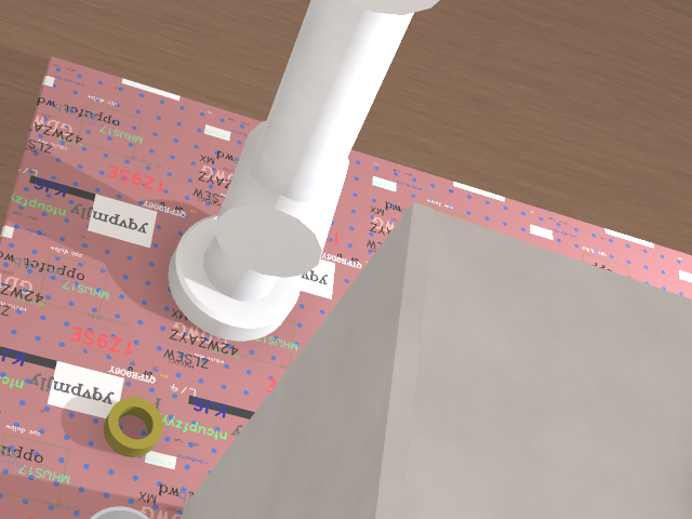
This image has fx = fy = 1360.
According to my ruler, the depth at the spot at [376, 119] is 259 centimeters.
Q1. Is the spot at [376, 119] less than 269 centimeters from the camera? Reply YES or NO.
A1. YES

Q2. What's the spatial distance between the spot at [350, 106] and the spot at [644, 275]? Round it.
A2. 58 centimeters

